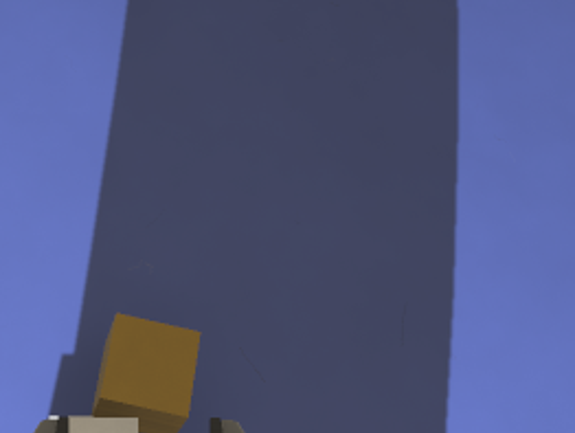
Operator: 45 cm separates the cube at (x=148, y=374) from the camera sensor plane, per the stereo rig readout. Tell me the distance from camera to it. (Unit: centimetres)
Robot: 45 cm
